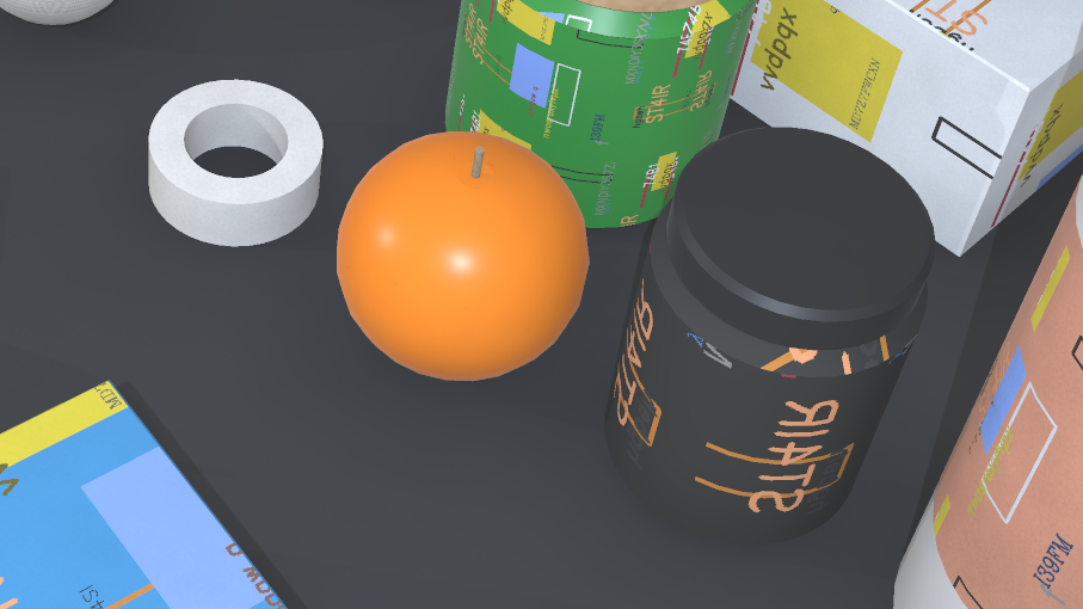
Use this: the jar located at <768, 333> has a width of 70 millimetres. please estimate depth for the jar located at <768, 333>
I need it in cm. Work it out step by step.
Physical size ≈ 7.0 cm (your figure)
Opposite edges: (639, 282), (894, 388)
Size in pixels = √((894 − 639)² + (388 − 282)²) = 276 px
Focal length ≈ 2110 px
Depth = focal length × physical size ÷ size in pixels = 2110 × 7.0 ÷ 276 = 53.5 cm
